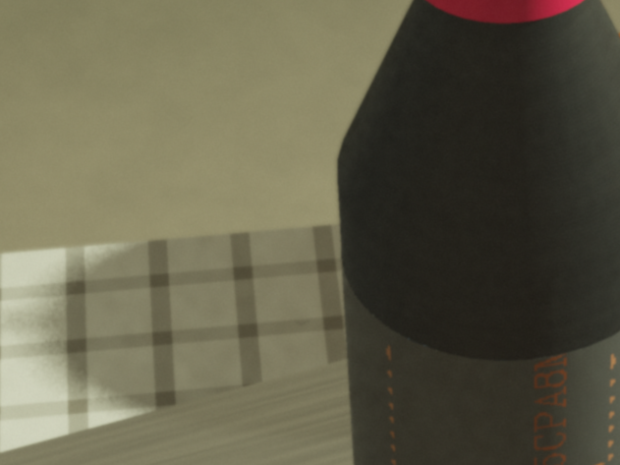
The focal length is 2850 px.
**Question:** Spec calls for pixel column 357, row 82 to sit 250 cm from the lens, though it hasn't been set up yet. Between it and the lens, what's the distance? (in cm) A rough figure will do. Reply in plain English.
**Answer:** The camera is 205 cm from pixel column 357, row 82.

